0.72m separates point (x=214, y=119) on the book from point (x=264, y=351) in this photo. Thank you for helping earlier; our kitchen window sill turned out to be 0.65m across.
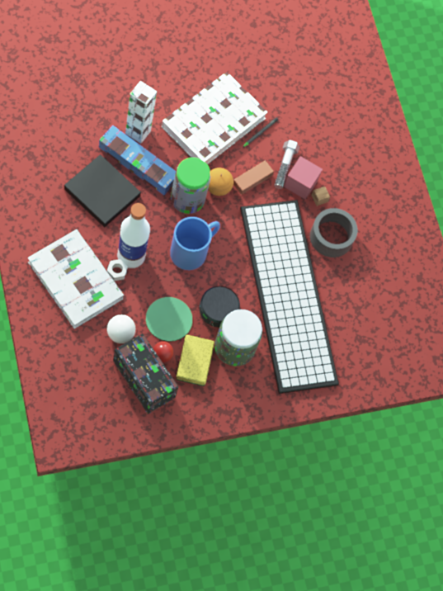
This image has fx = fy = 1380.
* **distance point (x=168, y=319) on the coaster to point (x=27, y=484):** 1.15m
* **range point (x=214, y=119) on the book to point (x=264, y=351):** 0.72m
